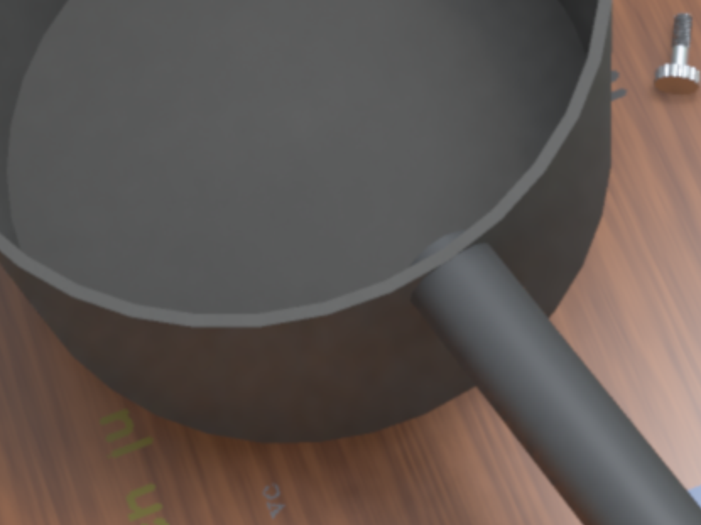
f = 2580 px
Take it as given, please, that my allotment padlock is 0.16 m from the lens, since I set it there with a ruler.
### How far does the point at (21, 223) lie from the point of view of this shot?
That's 0.685 m.

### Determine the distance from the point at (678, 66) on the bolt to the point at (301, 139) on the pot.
About 0.1 m, straight-line.

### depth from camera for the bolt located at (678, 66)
Approximately 0.671 m.

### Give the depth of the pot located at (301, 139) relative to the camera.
Estimated at 0.684 m.

